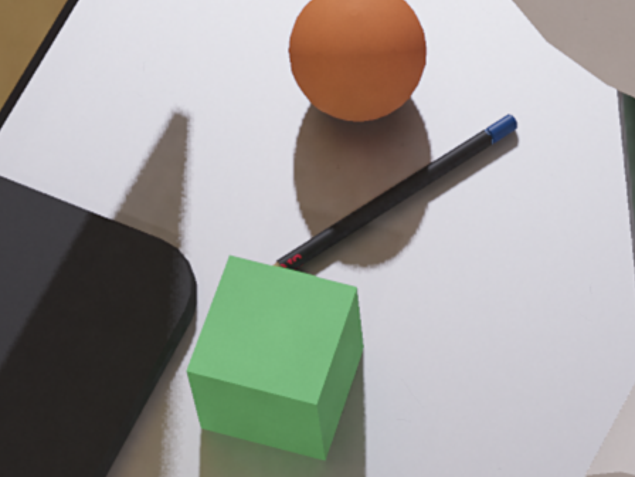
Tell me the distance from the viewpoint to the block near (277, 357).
39 inches
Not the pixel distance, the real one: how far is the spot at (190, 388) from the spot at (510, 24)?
8.9 inches
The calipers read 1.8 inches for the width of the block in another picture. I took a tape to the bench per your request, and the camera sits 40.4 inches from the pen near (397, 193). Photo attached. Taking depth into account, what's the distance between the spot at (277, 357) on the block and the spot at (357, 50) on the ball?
5.2 inches
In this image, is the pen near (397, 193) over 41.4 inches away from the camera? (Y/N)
N
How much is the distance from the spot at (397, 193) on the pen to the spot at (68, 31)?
6.2 inches
